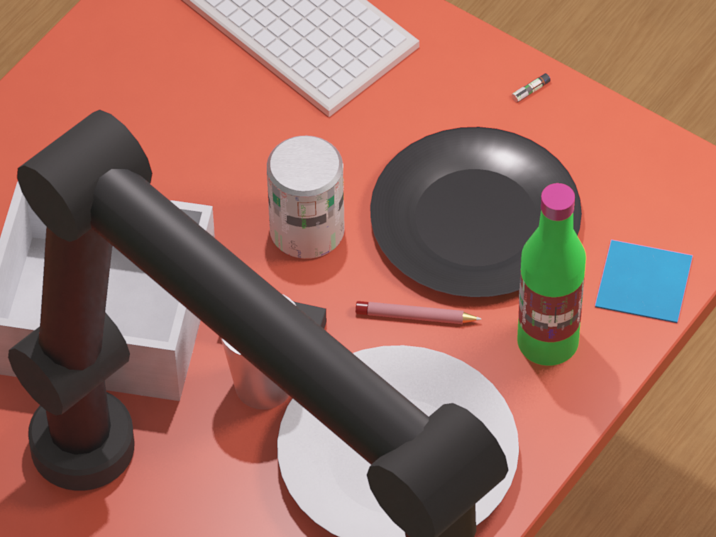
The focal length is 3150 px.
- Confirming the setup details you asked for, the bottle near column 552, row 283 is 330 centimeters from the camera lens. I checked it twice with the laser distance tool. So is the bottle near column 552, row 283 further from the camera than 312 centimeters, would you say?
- yep
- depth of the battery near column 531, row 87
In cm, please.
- 364 centimeters
